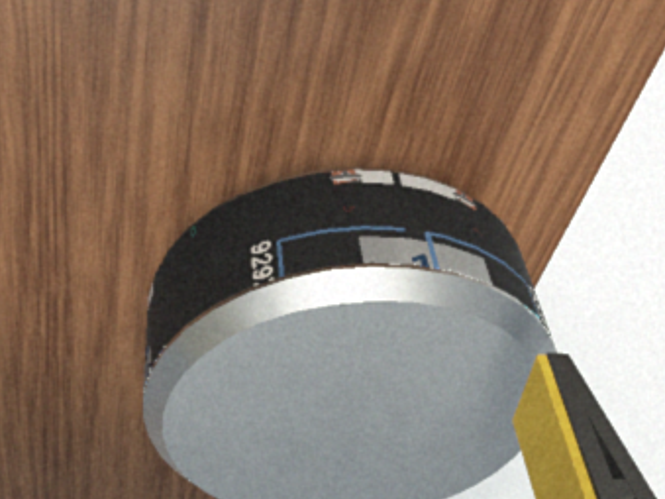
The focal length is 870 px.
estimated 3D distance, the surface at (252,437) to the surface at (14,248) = 64 millimeters
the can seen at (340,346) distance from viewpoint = 160 millimeters
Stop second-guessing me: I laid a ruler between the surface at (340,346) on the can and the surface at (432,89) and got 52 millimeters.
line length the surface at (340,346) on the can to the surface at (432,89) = 52 millimeters
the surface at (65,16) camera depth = 150 millimeters
